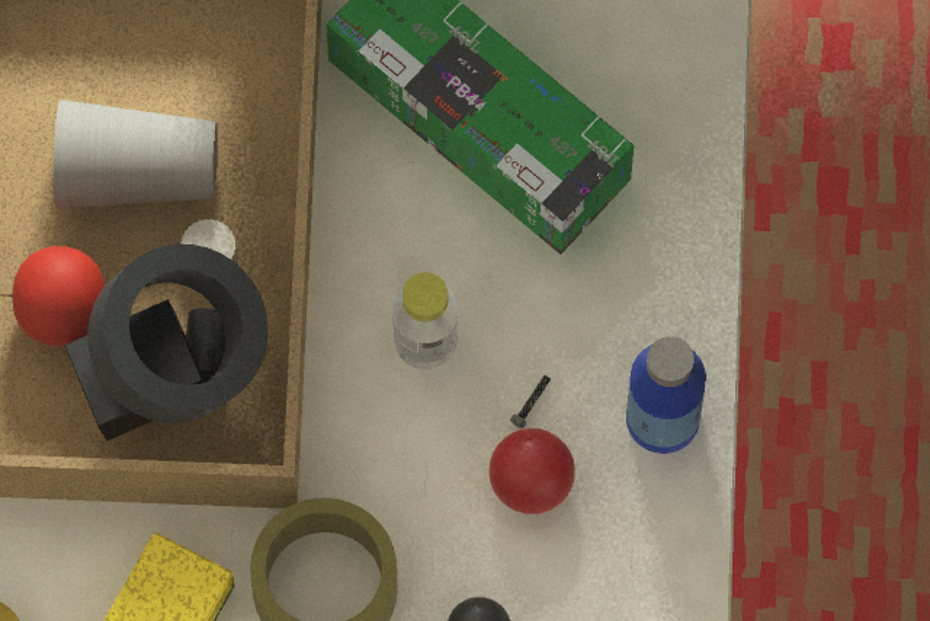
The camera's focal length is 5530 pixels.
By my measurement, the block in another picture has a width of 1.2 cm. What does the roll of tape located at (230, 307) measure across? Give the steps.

Depth ≈ 360.0 cm
Endpoints: (108, 389), (249, 277)
Apparent size = √((249 - 108)² + (389 - 277)²) = 180 px
True size = depth × apparent size / focal length = 360.0 × 180 / 5530 = 11.7 cm
